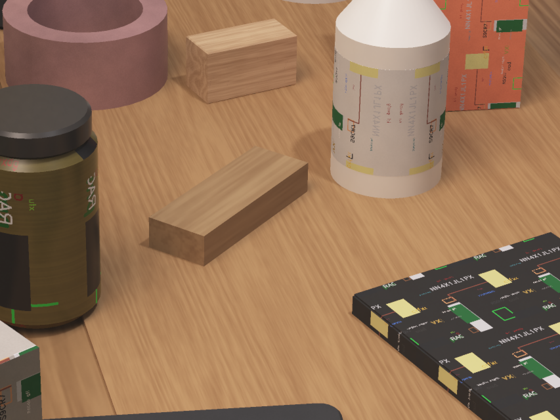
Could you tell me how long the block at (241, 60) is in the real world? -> 0.074 metres
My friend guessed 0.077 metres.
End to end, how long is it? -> 0.074 metres
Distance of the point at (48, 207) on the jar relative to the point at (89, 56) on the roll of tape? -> 0.273 metres
